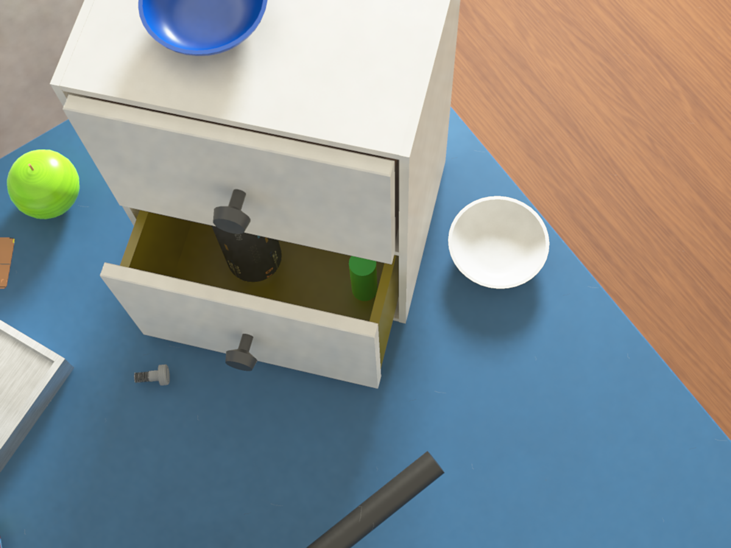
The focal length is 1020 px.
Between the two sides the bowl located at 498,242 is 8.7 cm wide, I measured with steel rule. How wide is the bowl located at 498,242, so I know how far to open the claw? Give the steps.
Physical size ≈ 8.7 cm (from the question)
So the width is 8.7 cm.
